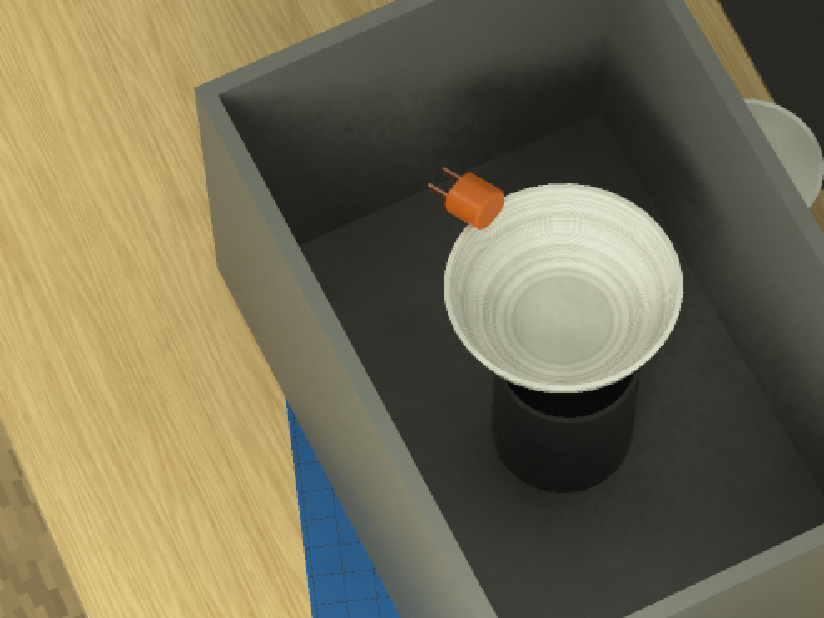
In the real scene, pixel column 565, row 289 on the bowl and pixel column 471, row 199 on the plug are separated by 0.3 feet, point to point.
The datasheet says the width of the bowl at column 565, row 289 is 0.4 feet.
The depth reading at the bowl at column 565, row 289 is 6.3 feet.
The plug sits 6.2 feet from the camera.
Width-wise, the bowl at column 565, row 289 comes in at 0.4 feet.
